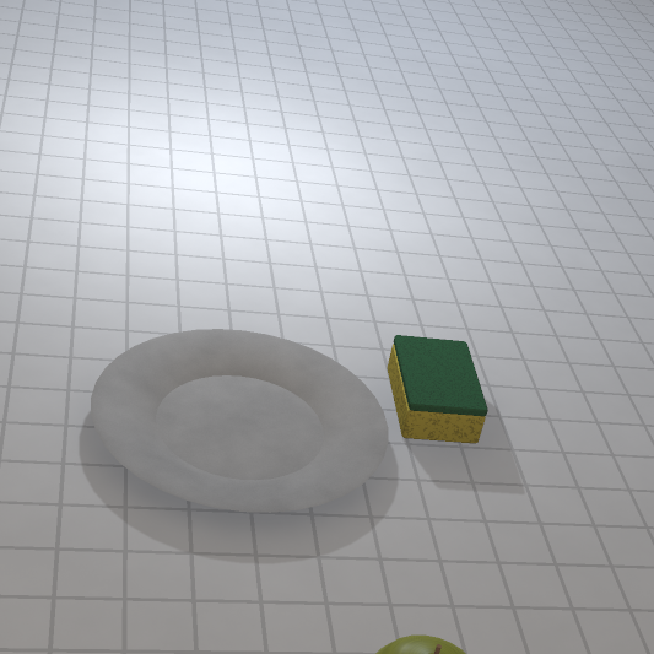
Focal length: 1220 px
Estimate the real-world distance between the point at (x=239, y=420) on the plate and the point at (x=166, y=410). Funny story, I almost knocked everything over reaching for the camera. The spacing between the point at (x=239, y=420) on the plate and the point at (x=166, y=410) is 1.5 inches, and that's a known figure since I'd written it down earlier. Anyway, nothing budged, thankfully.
The direct distance between the point at (x=239, y=420) on the plate and the point at (x=166, y=410) works out to 1.5 inches.
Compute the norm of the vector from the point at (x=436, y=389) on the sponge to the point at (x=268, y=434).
Between the point at (x=436, y=389) on the sponge and the point at (x=268, y=434), the distance is 3.7 inches.
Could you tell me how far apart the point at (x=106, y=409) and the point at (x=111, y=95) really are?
The straight-line distance between the point at (x=106, y=409) and the point at (x=111, y=95) is 16 inches.
